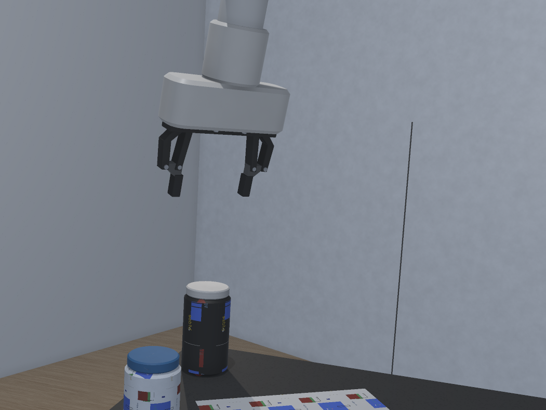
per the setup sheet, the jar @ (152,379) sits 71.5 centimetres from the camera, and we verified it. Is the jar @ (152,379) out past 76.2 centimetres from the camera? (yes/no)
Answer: no
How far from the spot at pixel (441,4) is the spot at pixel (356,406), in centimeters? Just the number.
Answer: 224
